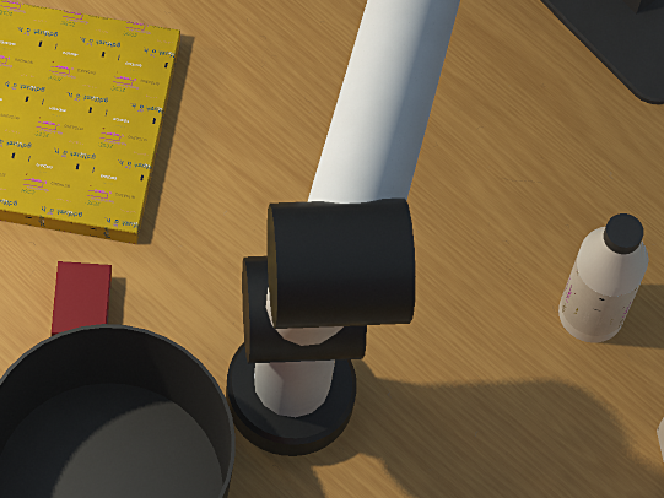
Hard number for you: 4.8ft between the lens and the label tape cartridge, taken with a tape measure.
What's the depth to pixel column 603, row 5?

7.4ft

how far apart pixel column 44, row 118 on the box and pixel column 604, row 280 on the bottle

1.7ft

